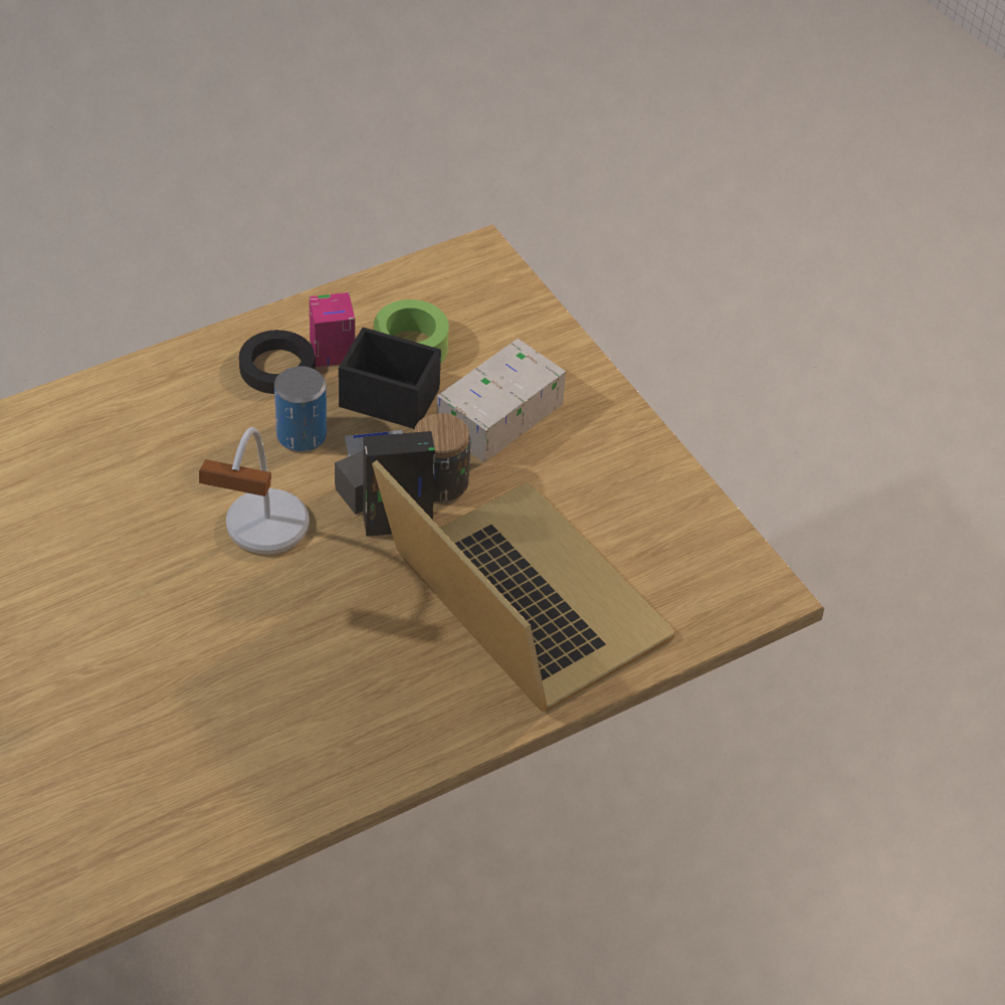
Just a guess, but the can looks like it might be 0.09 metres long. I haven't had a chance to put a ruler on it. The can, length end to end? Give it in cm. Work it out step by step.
Distance ≈ 326.1 cm
Opposite edges: (300, 366), (300, 450)
Apparent span = 450 − 366 = 84 px
Focal length ≈ 2250 px
Real span = distance × apparent span ÷ focal length = 326.1 × 84 ÷ 2250 = 12.2 cm
